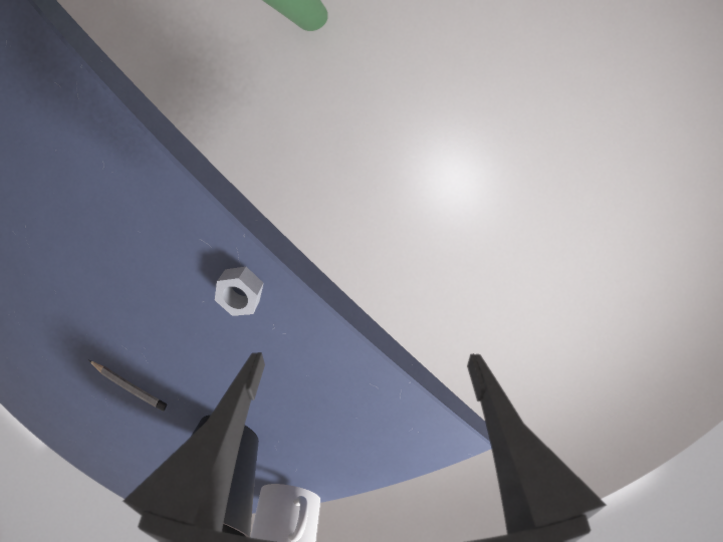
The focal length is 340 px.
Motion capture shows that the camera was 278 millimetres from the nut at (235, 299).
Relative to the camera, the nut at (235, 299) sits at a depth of 278 millimetres.
